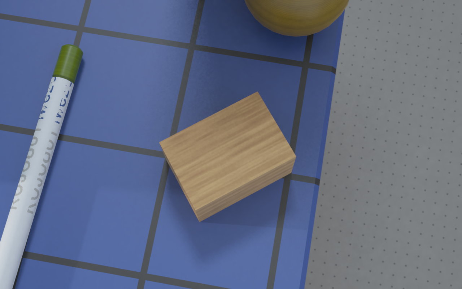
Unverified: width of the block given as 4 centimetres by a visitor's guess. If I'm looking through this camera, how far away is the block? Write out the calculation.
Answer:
True size ≈ 4.0 cm
Edges: (178, 182), (279, 128)
Size in the image = √((279 − 178)² + (182 − 128)²) = 115 px
Focal length ≈ 660 px
Depth = focal length × true size / size in the image = 660 × 4.0 / 115 = 23.0 cm
